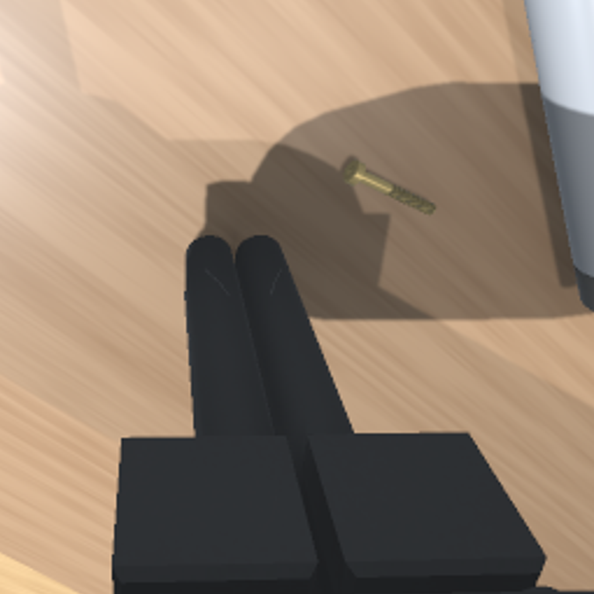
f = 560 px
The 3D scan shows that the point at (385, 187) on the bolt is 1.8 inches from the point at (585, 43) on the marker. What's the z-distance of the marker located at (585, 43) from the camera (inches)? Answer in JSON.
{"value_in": 4.4}
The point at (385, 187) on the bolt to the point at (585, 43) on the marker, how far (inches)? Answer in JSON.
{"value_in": 1.8}
